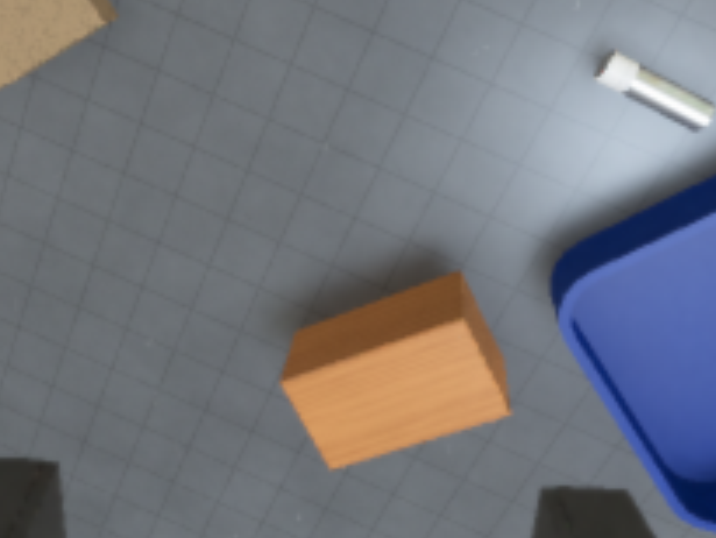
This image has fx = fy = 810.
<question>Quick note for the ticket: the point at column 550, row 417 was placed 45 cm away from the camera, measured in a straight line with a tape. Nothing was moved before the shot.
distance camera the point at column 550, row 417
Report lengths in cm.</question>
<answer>45 cm.</answer>
